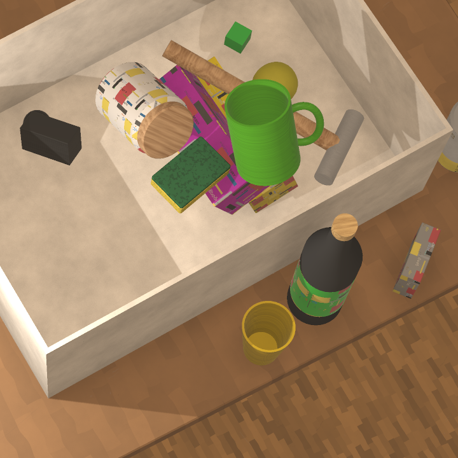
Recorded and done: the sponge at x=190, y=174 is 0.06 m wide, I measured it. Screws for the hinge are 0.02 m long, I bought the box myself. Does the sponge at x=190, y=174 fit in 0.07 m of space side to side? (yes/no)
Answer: yes
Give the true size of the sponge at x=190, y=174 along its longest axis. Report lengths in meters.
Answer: 0.09
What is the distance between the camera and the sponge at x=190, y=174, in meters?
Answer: 2.35
